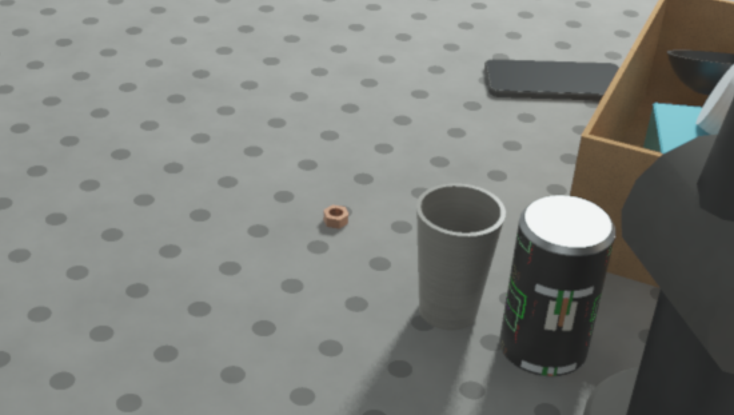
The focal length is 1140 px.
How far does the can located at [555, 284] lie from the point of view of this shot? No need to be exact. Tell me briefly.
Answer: 79 centimetres or so.
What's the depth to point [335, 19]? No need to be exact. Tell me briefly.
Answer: It's 129 centimetres away.
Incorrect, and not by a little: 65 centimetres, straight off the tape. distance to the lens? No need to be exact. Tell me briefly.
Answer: You said it's 65 centimetres.
